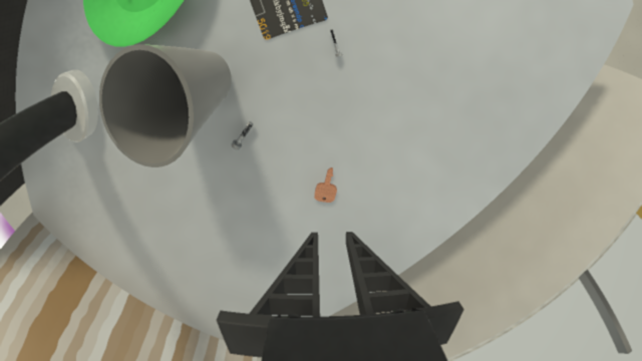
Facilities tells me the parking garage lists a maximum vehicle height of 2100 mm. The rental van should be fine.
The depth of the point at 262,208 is 262 mm.
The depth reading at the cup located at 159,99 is 162 mm.
